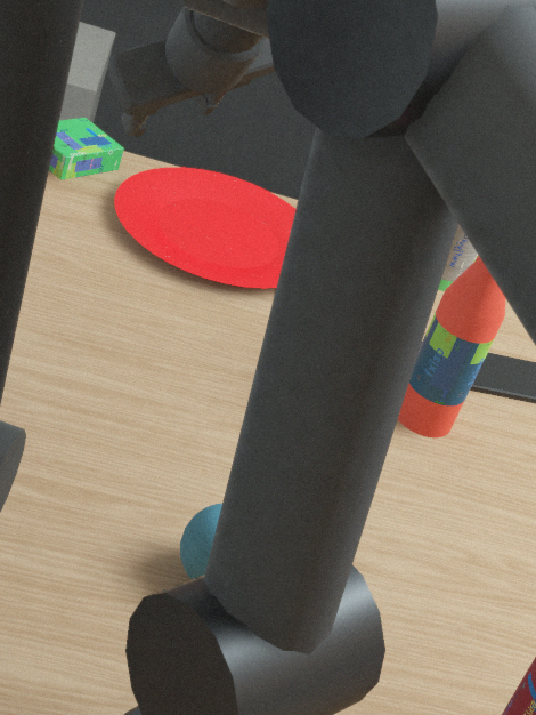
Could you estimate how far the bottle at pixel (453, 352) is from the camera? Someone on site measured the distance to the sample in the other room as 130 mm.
around 1165 mm
